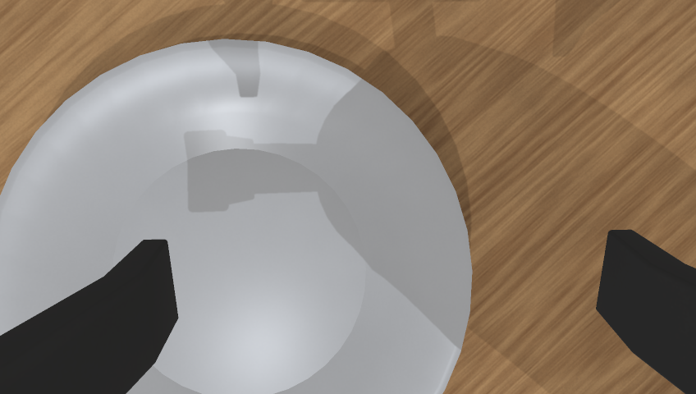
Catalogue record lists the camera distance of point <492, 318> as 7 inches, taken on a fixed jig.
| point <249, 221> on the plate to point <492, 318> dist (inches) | 3 |
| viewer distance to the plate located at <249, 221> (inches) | 7 |
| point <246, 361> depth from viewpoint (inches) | 7 |
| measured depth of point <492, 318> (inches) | 7 |
